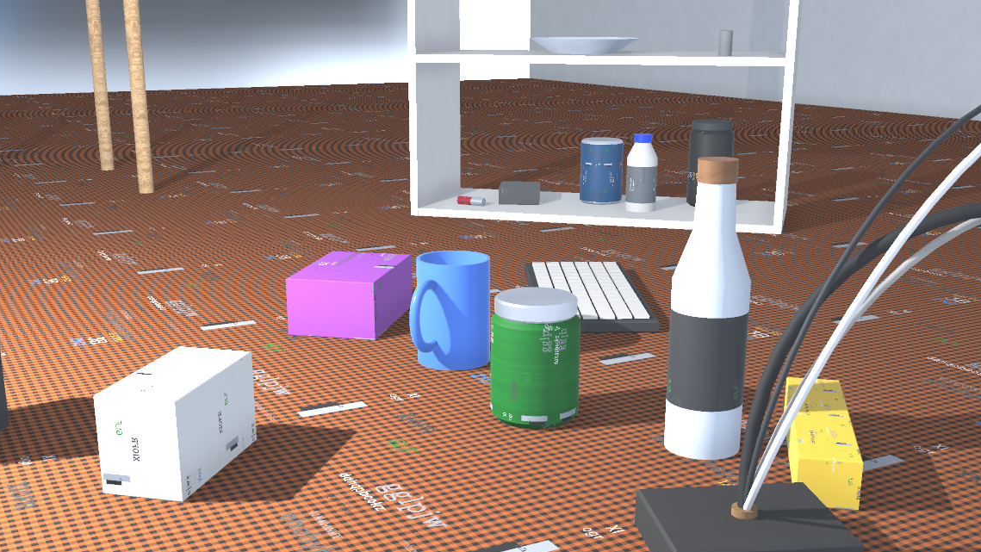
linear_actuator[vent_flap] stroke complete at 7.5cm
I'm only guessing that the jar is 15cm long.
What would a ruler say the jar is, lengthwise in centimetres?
12cm.
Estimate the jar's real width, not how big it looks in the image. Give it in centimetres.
7.3cm.
